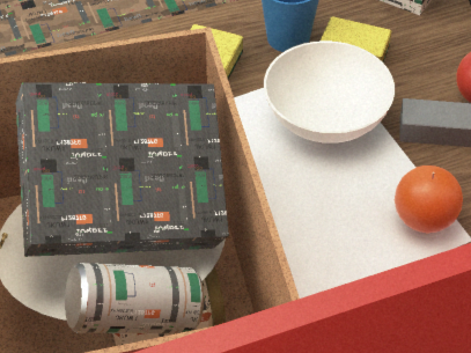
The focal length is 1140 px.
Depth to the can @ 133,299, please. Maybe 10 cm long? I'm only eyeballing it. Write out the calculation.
Actual span ≈ 13.1 cm
Edges: (65, 297), (202, 299)
Apparent span = √((202 - 65)² + (299 - 297)²) = 137 px
Distance = focal length × actual span / apparent span = 1140 × 13.1 / 137 = 109.0 cm
